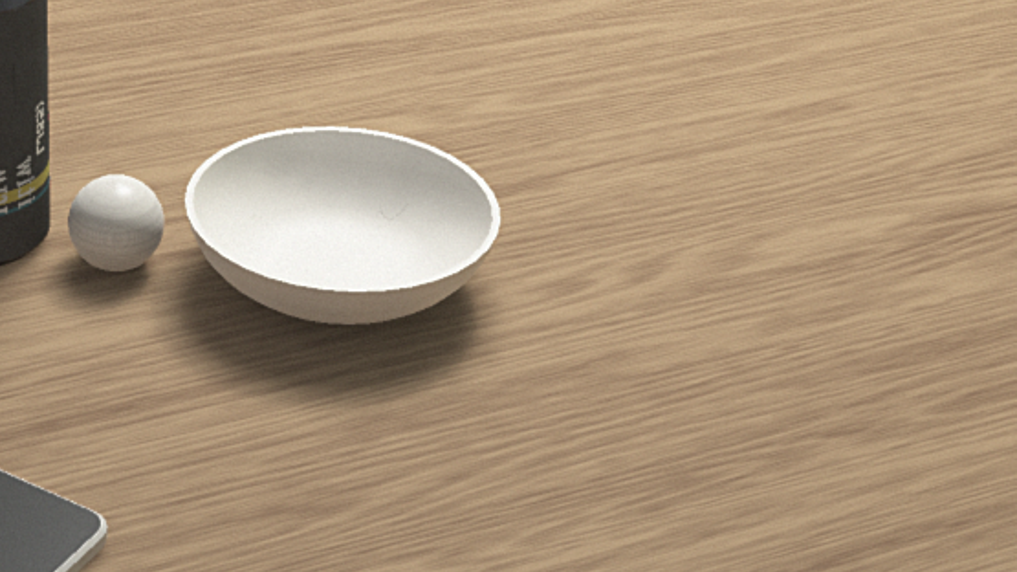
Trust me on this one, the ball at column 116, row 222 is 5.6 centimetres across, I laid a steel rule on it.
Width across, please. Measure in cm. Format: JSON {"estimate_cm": 5.6}
